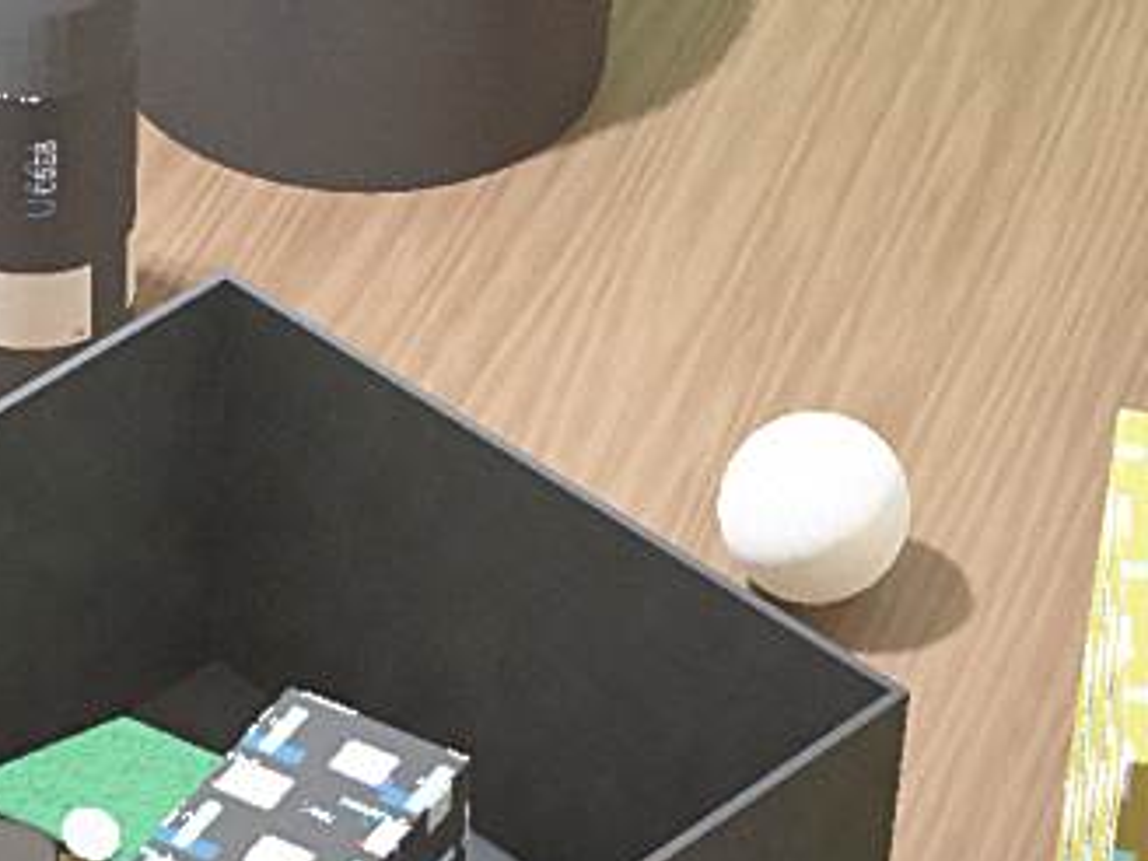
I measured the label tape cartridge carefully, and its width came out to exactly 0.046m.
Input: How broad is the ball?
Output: 0.06m or so.
